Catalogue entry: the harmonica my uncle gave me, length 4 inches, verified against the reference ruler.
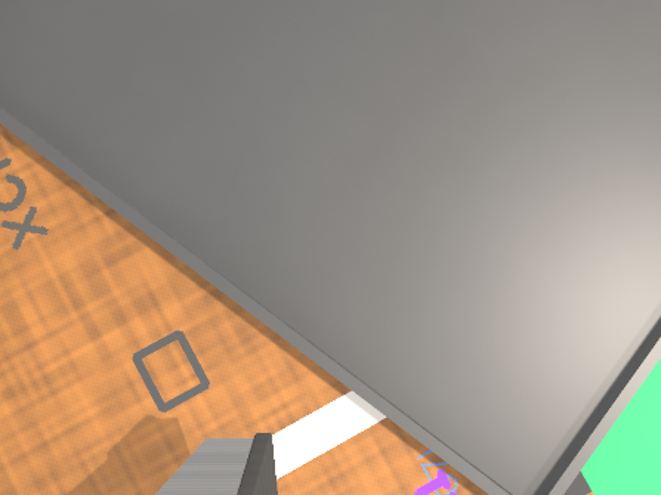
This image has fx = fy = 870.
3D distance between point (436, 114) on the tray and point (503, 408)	5 inches
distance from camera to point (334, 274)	13 inches
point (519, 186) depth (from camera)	13 inches
